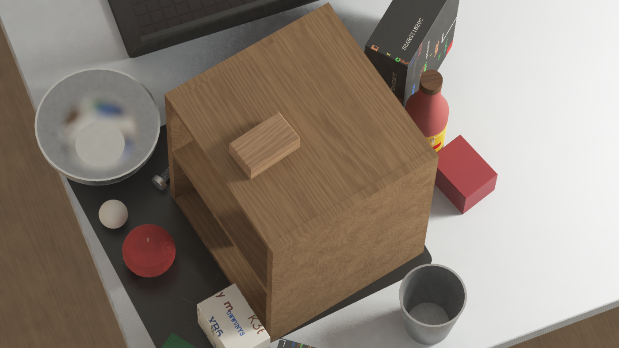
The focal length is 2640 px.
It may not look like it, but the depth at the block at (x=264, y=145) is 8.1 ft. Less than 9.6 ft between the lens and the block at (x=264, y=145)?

Yes.

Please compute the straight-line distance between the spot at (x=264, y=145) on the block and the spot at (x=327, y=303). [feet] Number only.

0.9

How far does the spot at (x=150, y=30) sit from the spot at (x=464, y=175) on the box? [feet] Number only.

1.2

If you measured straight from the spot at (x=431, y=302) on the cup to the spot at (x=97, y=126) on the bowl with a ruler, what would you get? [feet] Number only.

1.3

